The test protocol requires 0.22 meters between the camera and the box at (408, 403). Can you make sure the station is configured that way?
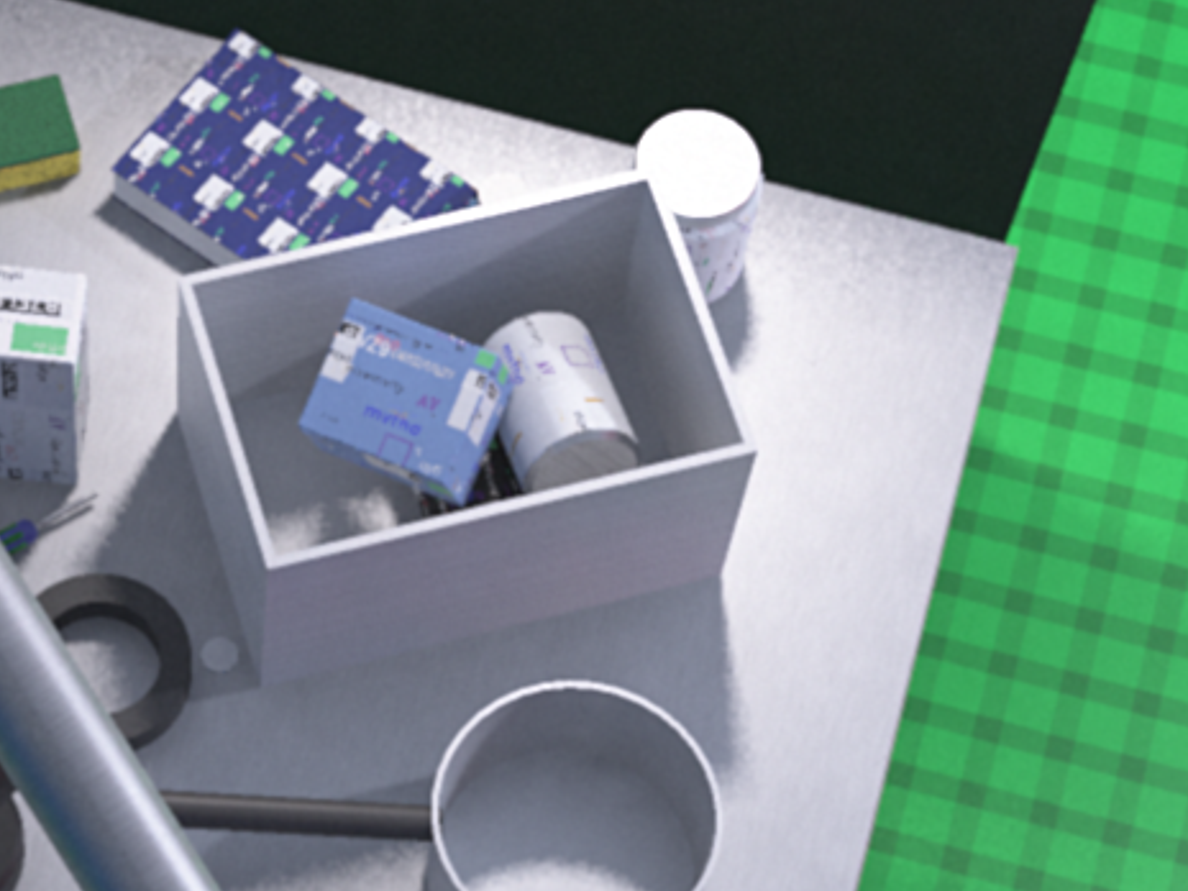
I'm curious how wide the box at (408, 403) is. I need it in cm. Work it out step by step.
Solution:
Distance from the camera ≈ 246.4 cm
Edge pixels: (323, 368), (490, 434)
Size in the image = √((490 − 323)² + (434 − 368)²) = 180 px
Focal length ≈ 4170 px
Physical size = distance from the camera × size in the image / focal length = 246.4 × 180 / 4170 = 10.6 cm
